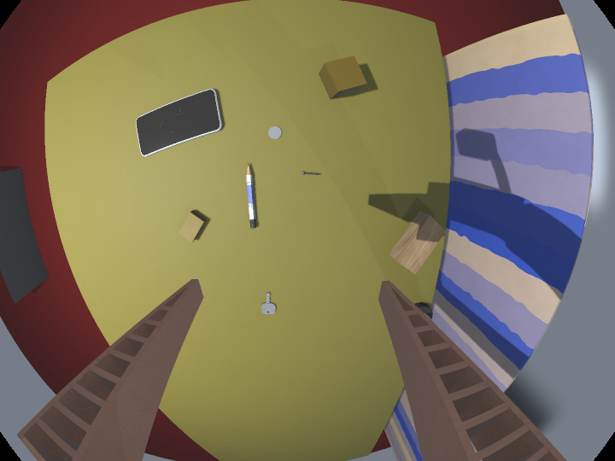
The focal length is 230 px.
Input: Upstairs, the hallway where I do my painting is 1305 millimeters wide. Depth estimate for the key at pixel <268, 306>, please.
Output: 391 millimeters
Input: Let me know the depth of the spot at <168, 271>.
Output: 349 millimeters
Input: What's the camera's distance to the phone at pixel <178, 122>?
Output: 272 millimeters
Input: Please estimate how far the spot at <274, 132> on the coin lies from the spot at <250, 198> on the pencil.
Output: 102 millimeters
